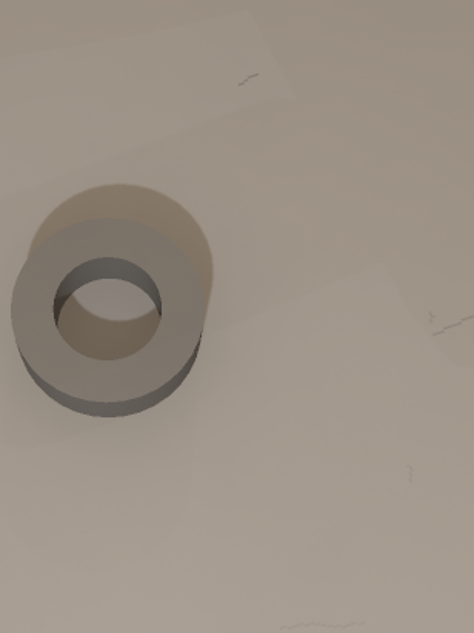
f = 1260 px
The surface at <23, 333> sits 36.6 cm from the camera.
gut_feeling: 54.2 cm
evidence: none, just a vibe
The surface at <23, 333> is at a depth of 36.6 cm.
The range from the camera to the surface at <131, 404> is 36.9 cm.
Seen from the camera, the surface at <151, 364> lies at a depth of 36.6 cm.
